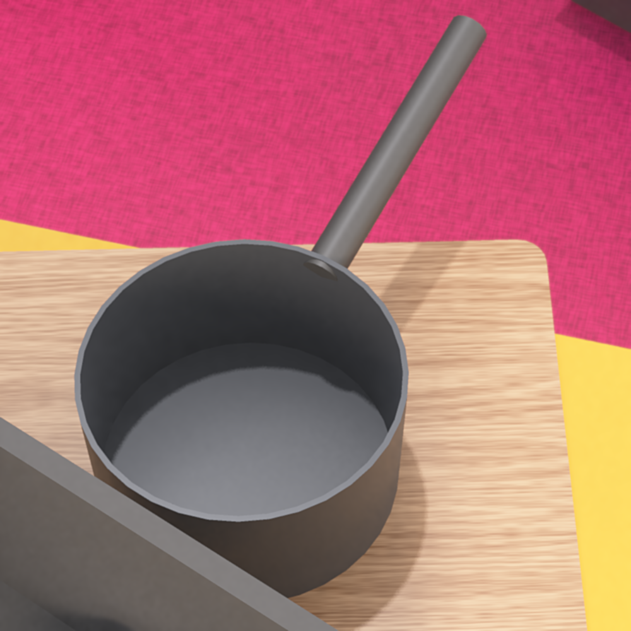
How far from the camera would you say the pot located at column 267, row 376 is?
About 1110 millimetres

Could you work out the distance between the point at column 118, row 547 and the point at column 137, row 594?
About 41 millimetres

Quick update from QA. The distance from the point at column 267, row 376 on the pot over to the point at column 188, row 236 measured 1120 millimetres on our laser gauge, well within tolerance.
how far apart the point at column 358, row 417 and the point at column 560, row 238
About 1154 millimetres

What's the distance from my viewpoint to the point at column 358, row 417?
About 1095 millimetres

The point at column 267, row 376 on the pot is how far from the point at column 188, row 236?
1120 millimetres

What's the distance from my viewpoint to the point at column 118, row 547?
About 894 millimetres

